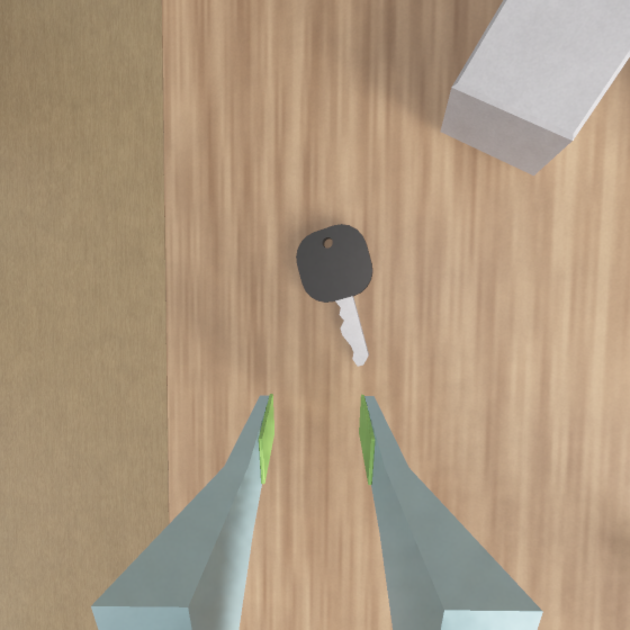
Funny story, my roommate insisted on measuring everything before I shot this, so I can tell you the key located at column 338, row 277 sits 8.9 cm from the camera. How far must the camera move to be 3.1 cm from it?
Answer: 5.8 cm
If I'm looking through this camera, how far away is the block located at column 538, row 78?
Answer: 6.1 cm
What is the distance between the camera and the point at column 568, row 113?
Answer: 6 cm
